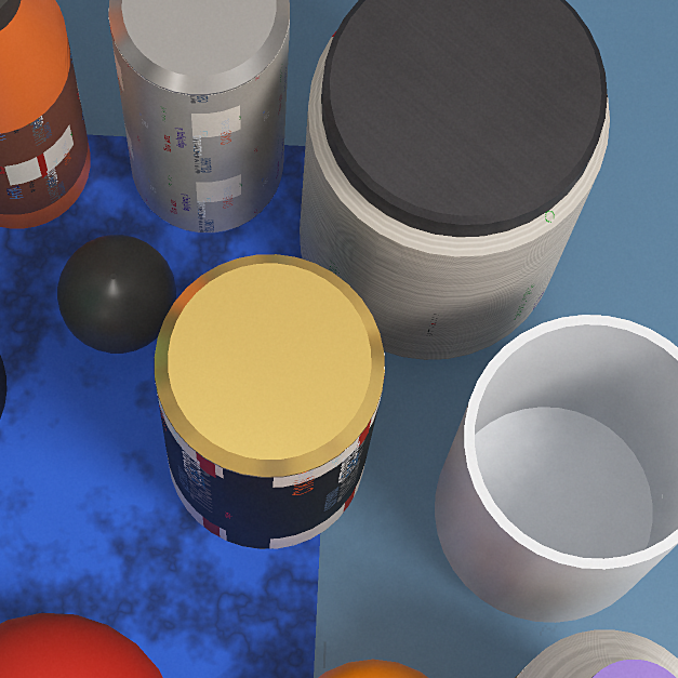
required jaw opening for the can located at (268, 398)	0.063 metres.
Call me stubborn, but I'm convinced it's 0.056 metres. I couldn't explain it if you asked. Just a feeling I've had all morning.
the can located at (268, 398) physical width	0.063 metres.
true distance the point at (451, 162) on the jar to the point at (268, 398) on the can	0.084 metres.
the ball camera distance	0.712 metres.
